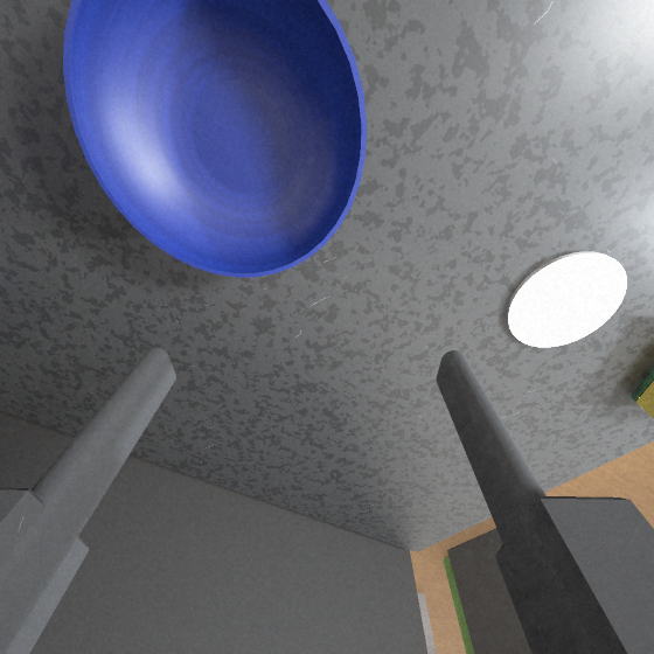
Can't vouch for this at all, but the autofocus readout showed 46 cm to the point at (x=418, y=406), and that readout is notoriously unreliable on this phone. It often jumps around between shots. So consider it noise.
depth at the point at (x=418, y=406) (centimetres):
35.3
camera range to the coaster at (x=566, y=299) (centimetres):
26.6
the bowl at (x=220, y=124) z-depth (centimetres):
20
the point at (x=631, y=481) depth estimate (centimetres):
163.1
